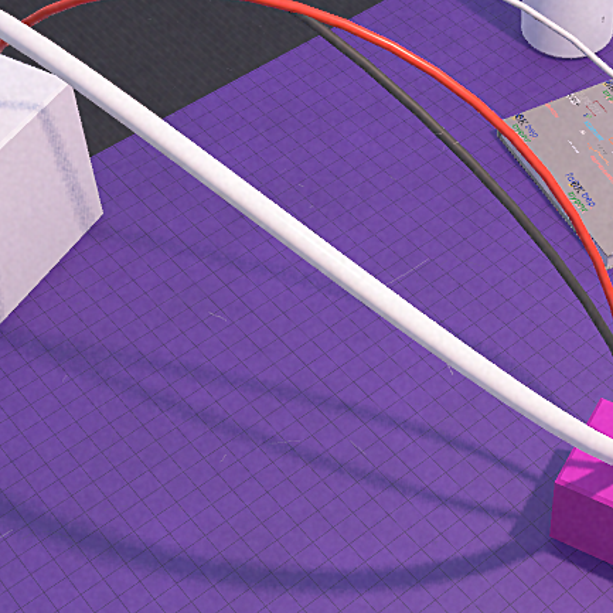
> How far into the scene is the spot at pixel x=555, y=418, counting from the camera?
I'd say 0.652 m.
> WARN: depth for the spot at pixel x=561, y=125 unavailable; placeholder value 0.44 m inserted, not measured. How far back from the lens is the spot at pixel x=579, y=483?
Approximately 0.737 m.
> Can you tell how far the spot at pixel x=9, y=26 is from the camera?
It's about 0.654 m away.
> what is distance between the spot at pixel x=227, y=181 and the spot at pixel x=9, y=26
Roughly 0.13 m.
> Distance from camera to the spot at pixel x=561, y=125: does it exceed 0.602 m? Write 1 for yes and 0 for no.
1
